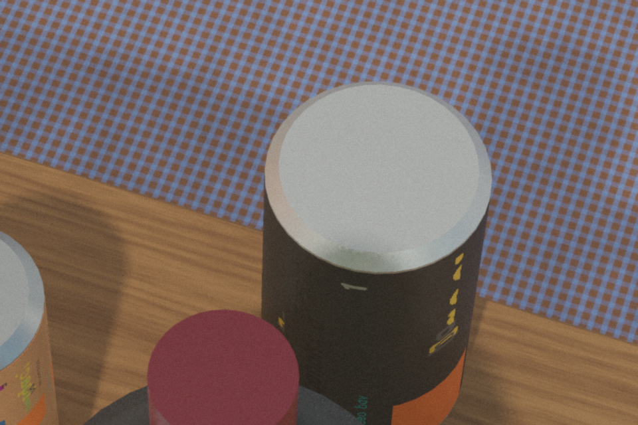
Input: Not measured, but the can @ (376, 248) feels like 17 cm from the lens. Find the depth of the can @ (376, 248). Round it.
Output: 78 cm
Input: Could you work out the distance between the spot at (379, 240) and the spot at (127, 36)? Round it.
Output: 126 cm
